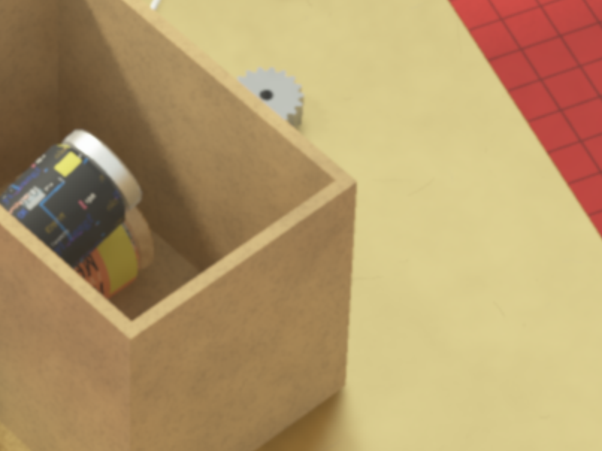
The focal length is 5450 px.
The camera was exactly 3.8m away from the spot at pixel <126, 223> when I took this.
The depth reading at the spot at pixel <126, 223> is 3.8m.
